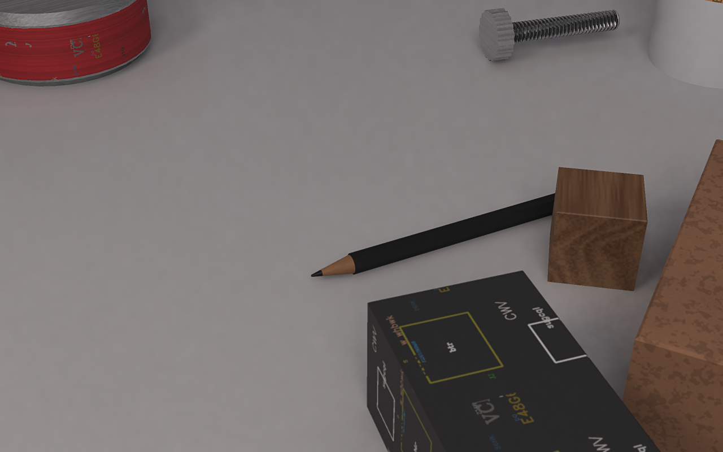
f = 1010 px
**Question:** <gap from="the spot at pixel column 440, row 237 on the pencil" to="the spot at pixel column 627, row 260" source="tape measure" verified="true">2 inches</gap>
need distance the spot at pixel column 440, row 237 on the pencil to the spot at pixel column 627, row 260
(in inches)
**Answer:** 2 inches

